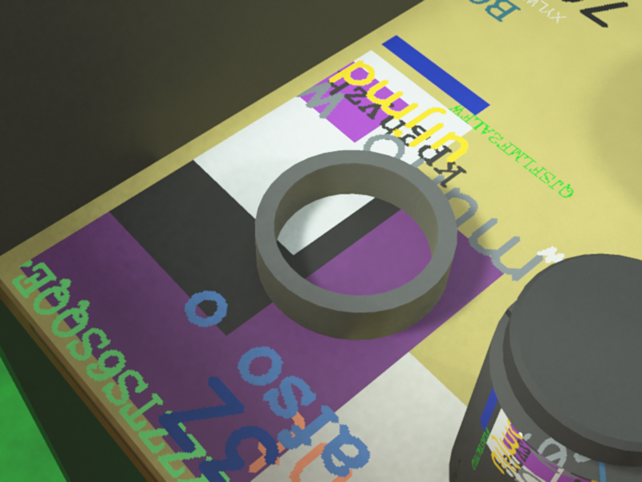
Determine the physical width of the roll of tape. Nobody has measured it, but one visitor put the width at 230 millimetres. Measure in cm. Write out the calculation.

Distance from the camera ≈ 41.5 cm
Edges: (256, 245), (456, 245)
Size in pixels = 456 − 256 = 200 px
Focal length ≈ 910 px
Actual size = distance from the camera × size in pixels ÷ focal length = 41.5 × 200 ÷ 910 = 9.1 cm
